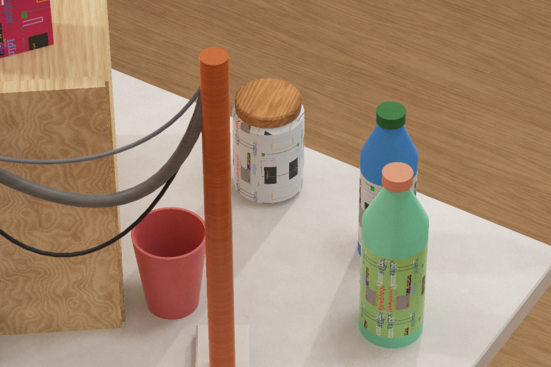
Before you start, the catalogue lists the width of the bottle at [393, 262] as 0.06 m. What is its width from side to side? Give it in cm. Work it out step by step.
True size = 6.0 cm (your figure)
There's nothing to calculate: the width is 6.0 cm.
